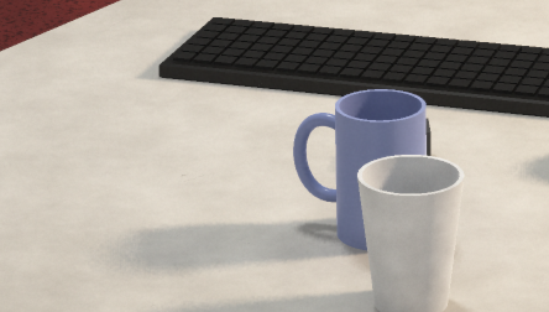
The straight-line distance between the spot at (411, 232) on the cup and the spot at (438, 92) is 1.4ft.
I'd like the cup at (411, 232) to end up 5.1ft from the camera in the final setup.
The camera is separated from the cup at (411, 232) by 5.2ft.
